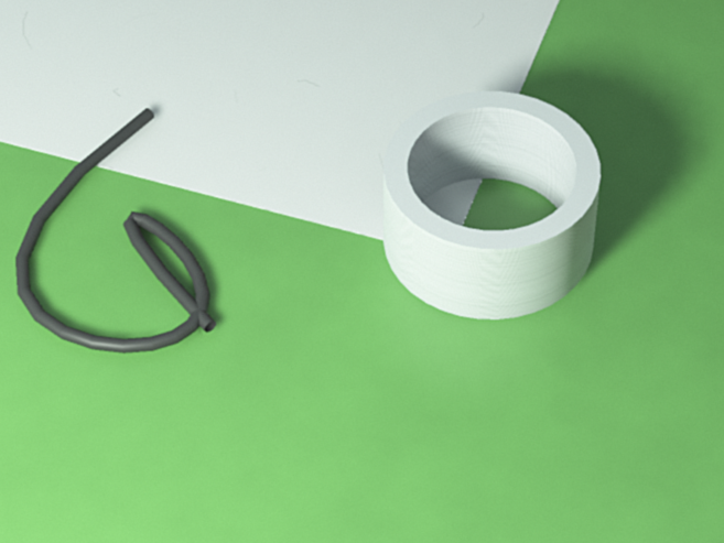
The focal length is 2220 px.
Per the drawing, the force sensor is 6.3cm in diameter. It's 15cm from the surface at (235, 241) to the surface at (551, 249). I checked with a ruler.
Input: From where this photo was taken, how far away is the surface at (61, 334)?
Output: Around 96.7cm
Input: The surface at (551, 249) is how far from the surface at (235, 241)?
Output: 15cm
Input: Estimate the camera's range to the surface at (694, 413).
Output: Around 94.3cm
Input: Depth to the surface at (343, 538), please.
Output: Around 90.4cm
